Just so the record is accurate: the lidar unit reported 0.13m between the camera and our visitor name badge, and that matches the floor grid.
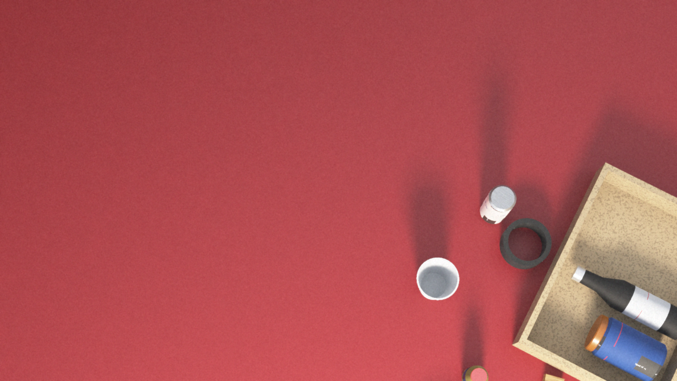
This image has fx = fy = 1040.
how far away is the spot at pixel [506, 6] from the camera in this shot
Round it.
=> Approximately 2.2m
